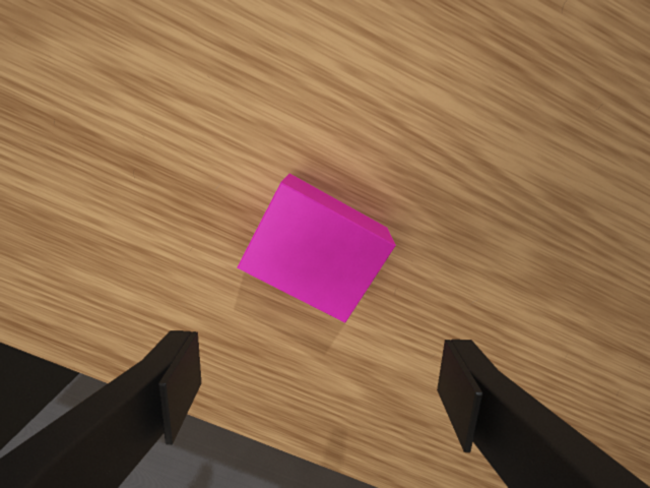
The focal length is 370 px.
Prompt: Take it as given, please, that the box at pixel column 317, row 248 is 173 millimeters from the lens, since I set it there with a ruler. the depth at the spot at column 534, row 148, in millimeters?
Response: About 187 millimeters

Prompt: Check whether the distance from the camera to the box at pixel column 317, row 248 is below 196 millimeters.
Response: Yes

